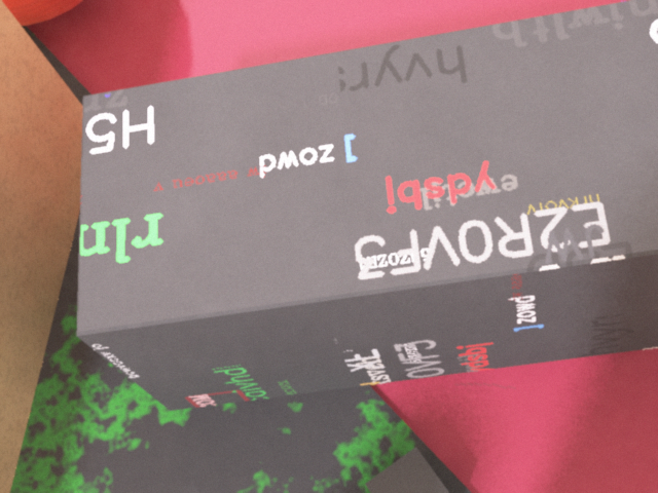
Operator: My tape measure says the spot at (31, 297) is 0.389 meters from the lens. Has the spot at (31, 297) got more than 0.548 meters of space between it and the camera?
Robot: No.
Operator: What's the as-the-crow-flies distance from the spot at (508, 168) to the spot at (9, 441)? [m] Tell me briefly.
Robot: Straight line: 0.205 meters.
